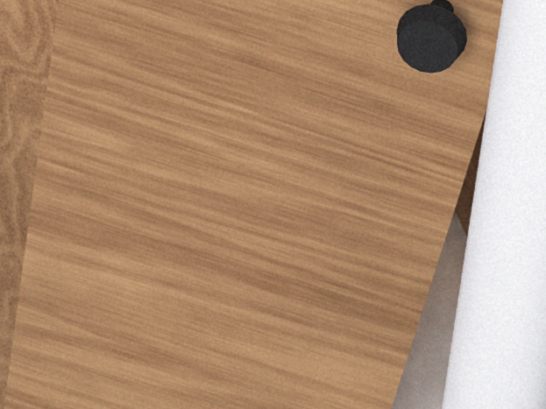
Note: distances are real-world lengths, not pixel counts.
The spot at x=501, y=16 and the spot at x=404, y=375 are 20.3 inches apart.
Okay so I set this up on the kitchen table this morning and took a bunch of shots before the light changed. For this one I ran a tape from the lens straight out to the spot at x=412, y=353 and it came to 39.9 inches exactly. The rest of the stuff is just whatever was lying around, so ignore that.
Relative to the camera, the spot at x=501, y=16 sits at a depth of 21.8 inches.
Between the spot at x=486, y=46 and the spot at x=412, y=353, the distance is 13 inches.
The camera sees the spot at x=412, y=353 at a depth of 39.9 inches.
